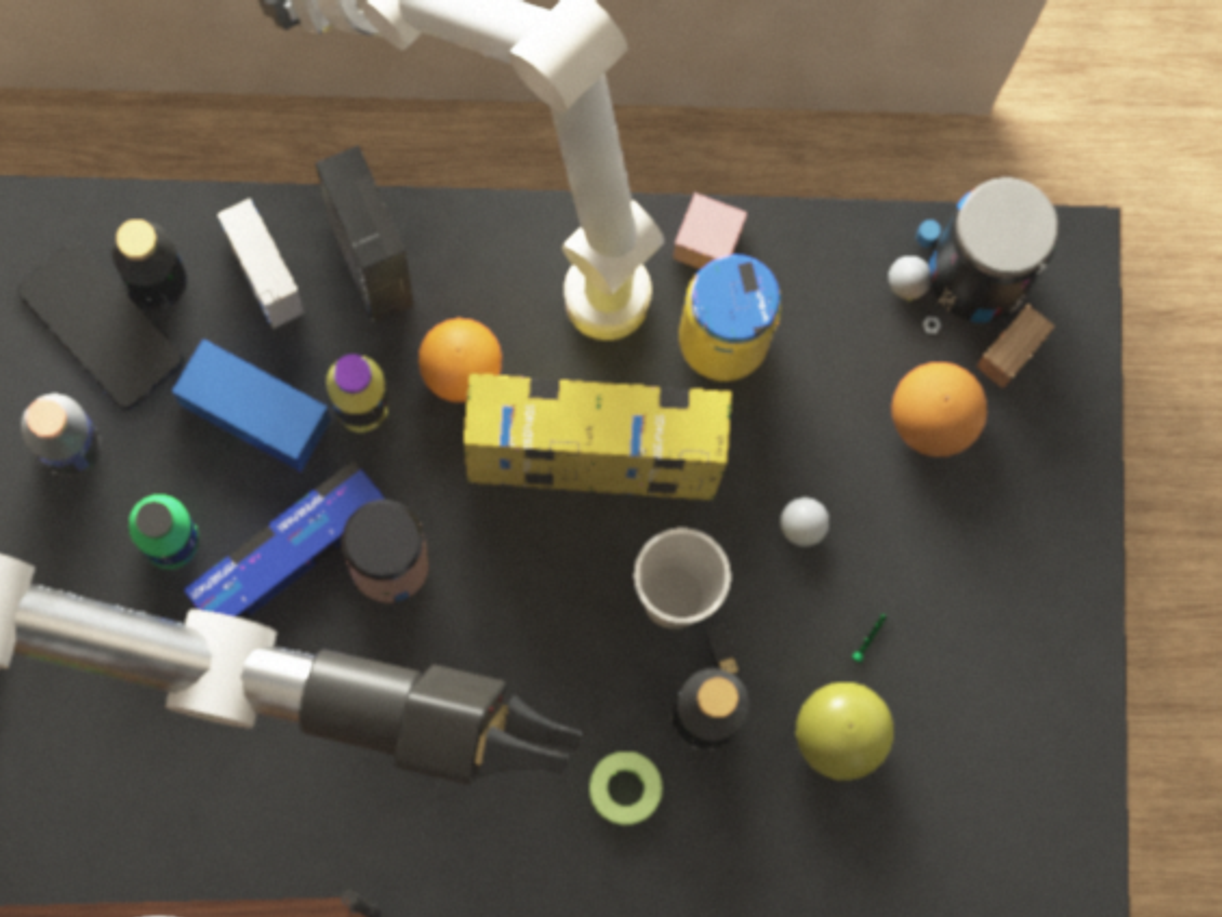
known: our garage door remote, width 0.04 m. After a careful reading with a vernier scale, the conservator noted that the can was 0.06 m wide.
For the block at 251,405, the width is 0.05 m.
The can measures 0.06 m across.
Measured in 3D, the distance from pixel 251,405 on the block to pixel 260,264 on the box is 0.11 m.
